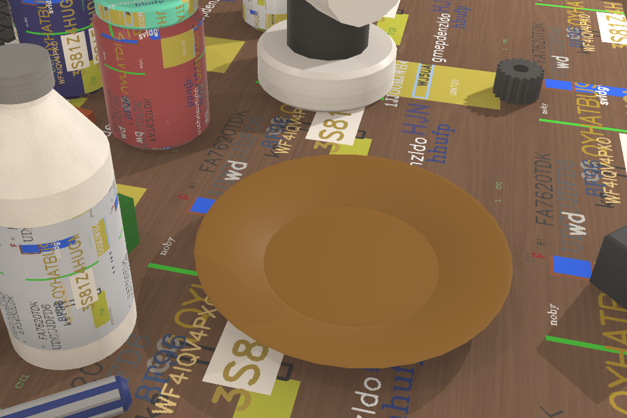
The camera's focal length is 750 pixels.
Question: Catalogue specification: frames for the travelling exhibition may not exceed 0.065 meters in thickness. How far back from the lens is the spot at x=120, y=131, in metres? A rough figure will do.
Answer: Around 0.53 meters

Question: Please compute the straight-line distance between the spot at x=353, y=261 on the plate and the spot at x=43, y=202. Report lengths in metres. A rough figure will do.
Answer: Around 0.19 meters

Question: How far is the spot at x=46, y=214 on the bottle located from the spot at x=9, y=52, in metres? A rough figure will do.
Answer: Around 0.07 meters

